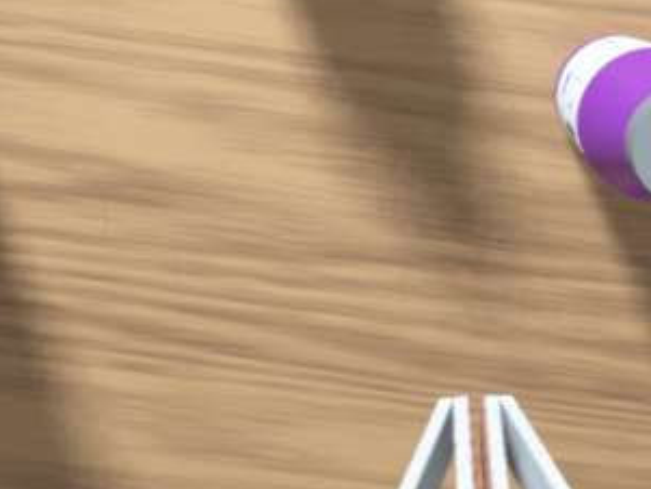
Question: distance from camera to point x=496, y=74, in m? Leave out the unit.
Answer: 0.388

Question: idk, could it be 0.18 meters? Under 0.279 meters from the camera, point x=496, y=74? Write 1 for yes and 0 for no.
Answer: 0

